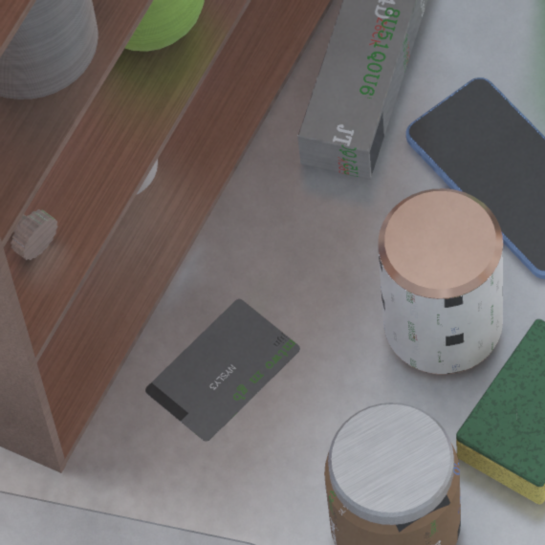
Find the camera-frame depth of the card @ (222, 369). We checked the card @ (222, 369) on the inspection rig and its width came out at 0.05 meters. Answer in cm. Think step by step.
True size = 5.0 cm (your figure)
Opposite edges: (194, 341), (251, 398)
Apparent size = √((251 - 194)² + (398 - 341)²) = 81 px
Focal length ≈ 3220 px
Distance = focal length × true size / apparent size = 3220 × 5.0 / 81 = 198.8 cm
